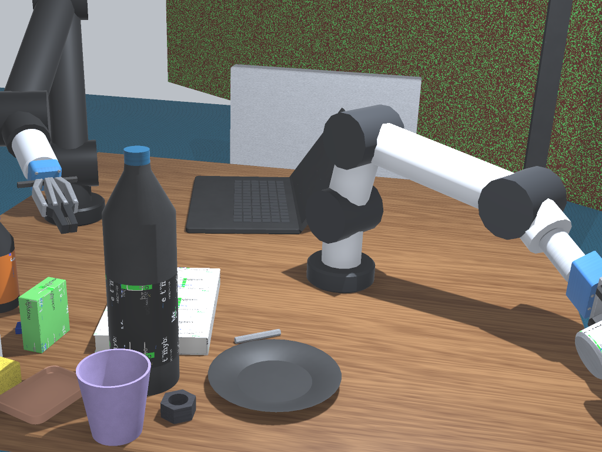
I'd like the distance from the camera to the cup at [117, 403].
about 84.9 cm

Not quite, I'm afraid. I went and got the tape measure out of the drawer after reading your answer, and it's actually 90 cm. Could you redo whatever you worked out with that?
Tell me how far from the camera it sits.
90 cm

